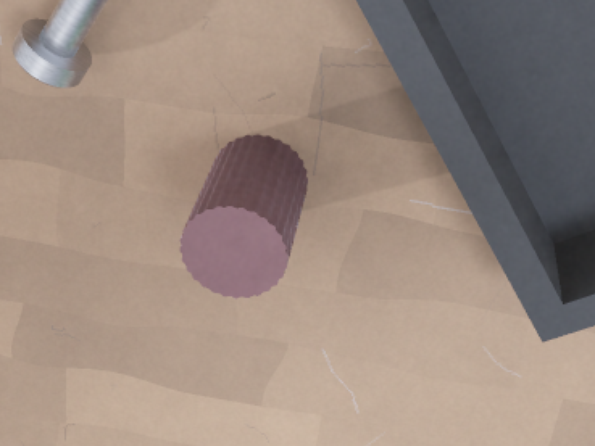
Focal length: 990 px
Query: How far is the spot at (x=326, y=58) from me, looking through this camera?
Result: 19.5 cm
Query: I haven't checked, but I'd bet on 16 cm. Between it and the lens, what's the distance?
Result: 19.5 cm
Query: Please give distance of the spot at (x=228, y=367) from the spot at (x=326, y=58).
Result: 8.4 cm
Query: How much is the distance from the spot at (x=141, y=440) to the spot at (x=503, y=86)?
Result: 13.2 cm
